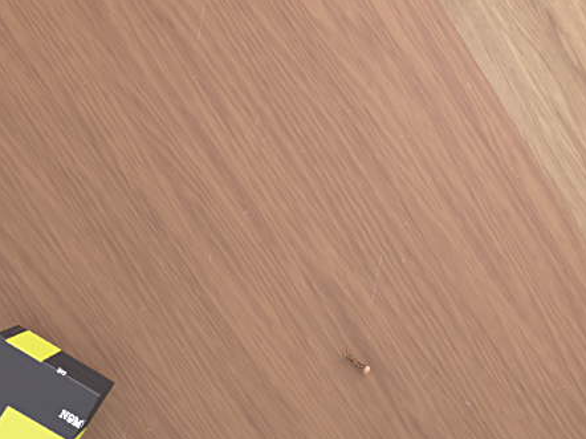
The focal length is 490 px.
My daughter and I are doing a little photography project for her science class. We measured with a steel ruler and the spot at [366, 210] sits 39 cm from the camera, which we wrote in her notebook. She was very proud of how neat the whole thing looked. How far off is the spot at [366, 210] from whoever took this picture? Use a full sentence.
Seen from the camera, the spot at [366, 210] lies at a depth of 39 cm.
